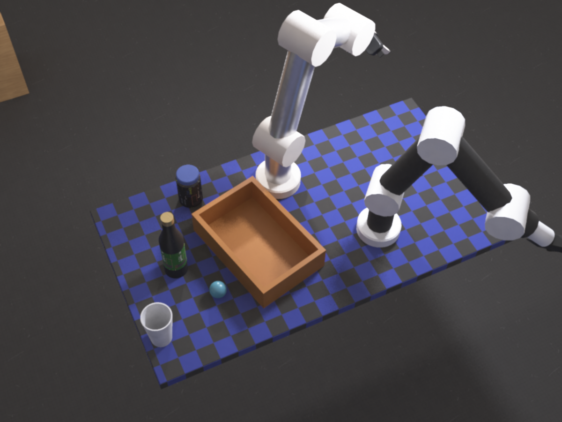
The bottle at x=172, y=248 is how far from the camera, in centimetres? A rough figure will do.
189 centimetres.
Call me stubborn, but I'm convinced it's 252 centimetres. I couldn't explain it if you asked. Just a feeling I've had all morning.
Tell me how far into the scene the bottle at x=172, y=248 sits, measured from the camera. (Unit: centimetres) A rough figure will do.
Depth: 189 centimetres.
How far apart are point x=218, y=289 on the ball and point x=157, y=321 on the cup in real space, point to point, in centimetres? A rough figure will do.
Looks like 17 centimetres.
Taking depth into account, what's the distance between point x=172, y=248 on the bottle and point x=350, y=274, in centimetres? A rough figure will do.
It's about 46 centimetres.
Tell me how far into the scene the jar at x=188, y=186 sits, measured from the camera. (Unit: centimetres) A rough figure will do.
Somewhere near 205 centimetres.
